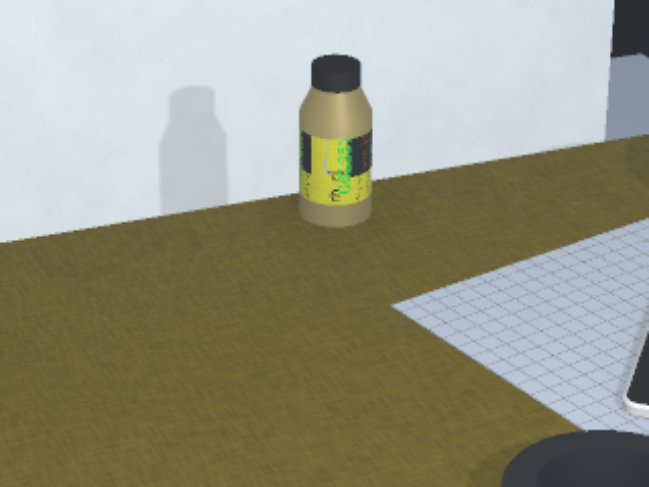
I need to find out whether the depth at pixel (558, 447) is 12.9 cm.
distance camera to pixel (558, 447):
107.4 cm.
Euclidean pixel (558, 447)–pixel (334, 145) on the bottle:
31.6 cm.
